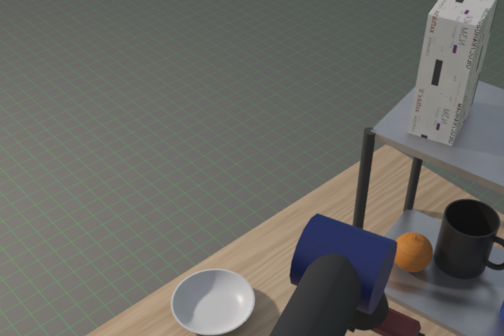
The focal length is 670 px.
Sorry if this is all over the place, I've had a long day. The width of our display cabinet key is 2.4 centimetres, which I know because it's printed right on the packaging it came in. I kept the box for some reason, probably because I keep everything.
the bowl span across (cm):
12.9
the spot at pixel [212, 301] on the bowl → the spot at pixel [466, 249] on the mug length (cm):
40.5
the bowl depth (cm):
106.2
